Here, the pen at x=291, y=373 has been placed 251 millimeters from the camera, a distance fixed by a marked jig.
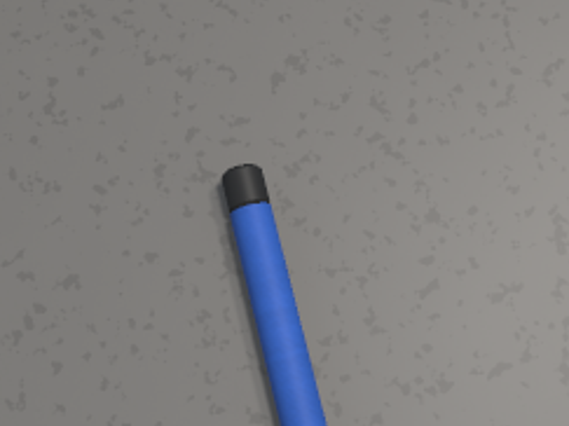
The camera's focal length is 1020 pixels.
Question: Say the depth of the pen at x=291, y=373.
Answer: 251 millimeters

